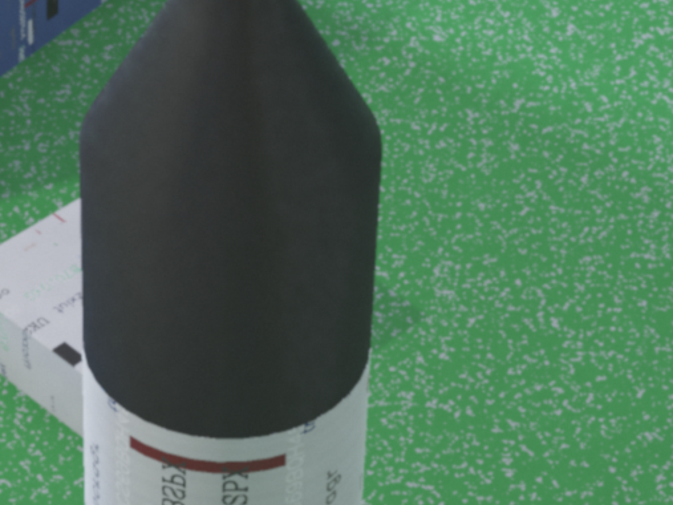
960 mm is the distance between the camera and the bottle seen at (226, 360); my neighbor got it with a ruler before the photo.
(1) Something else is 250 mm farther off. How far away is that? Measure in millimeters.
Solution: 1210 mm.
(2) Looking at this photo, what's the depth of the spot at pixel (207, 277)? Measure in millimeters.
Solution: 939 mm.
